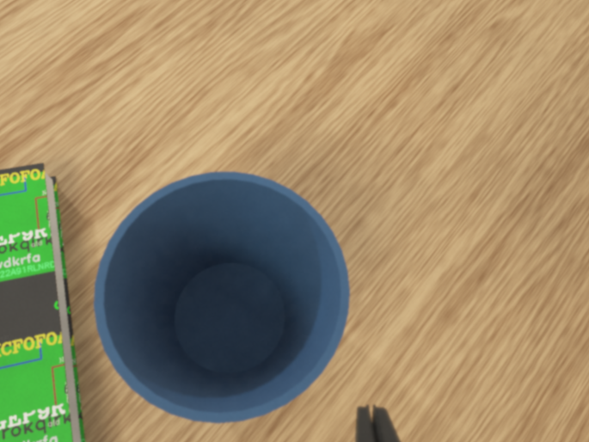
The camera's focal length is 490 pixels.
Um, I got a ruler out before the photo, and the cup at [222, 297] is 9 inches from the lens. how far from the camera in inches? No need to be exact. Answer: 9
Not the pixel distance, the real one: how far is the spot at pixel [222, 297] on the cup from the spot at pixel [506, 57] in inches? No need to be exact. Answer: 9
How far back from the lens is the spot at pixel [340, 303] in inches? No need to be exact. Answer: 6
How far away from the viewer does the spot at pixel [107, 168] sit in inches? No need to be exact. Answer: 10
